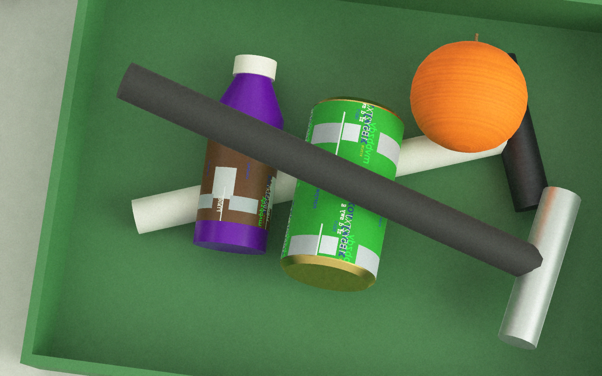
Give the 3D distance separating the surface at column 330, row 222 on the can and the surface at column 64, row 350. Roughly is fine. Around 22 centimetres.
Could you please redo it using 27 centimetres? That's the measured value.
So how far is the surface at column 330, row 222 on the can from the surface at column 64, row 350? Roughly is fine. 27 centimetres.
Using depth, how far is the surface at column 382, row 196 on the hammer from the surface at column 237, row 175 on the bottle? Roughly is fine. Around 13 centimetres.
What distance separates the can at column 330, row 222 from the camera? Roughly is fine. Around 138 centimetres.
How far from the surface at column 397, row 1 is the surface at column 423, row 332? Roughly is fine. Around 29 centimetres.
